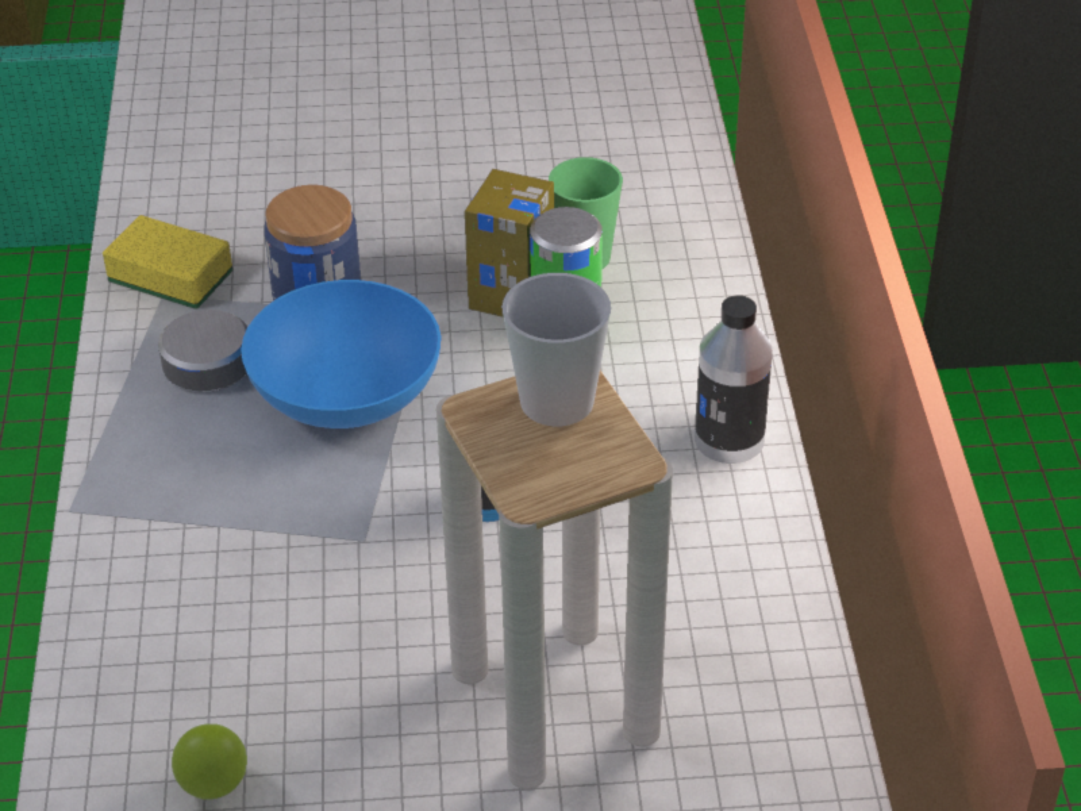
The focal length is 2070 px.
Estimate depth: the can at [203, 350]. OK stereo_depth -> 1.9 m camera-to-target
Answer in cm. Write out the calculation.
Distance from the camera ≈ 190.0 cm (as stated)
There's nothing to calculate: the depth is 190.0 cm.
